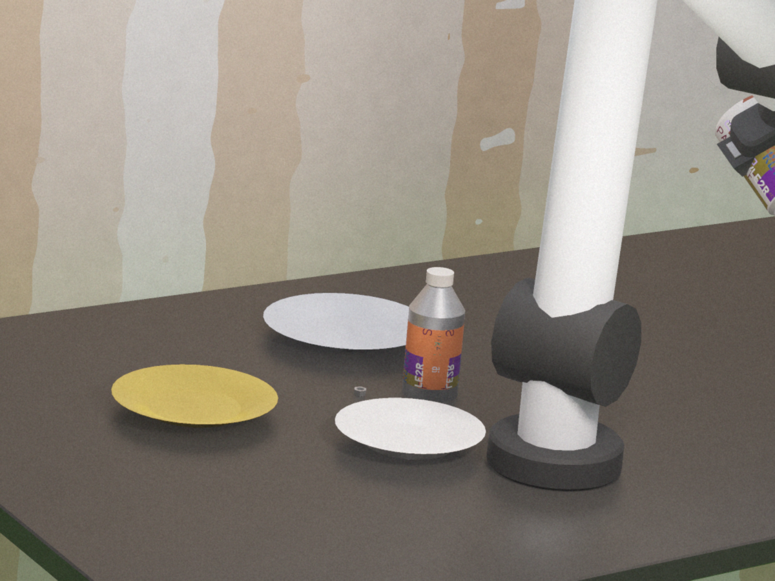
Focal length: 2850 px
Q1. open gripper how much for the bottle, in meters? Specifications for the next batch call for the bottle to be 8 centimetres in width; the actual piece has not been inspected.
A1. 0.06 metres.

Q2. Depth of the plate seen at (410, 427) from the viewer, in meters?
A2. 3.06 metres.

